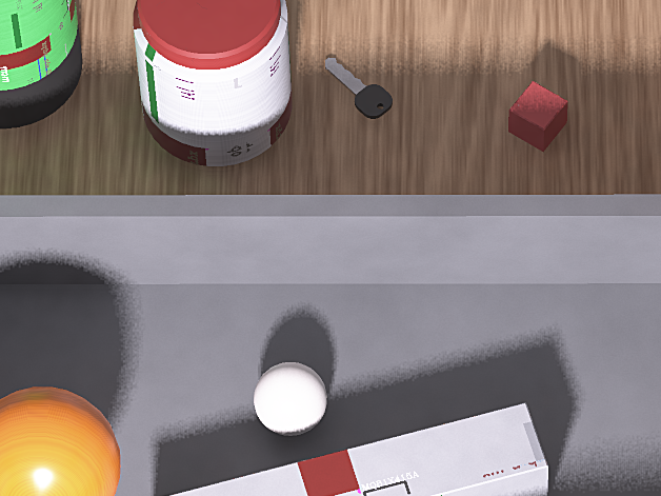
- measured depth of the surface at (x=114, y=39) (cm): 257
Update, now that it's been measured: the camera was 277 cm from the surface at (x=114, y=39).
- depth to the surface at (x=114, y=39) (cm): 277
